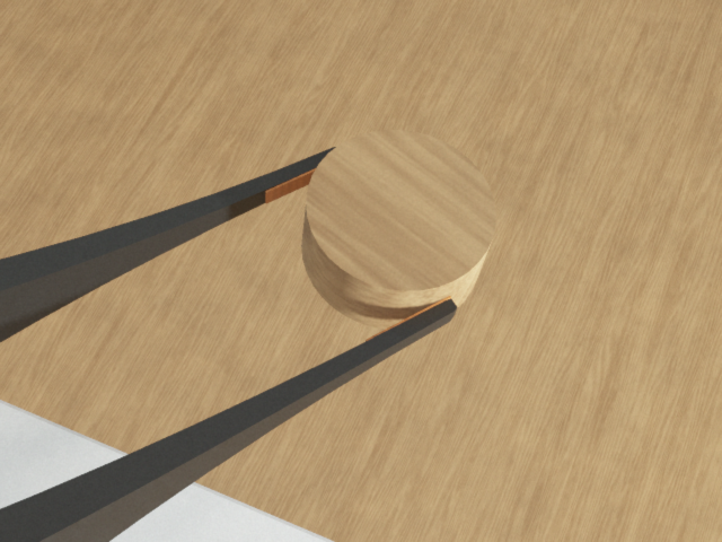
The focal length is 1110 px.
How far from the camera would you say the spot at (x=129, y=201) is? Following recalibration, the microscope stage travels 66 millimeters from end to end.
1510 millimeters.
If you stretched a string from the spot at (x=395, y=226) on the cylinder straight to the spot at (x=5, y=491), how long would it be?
345 millimeters.
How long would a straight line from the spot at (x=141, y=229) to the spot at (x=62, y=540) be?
77 millimeters.
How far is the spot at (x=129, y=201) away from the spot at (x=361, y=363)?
1294 millimeters.
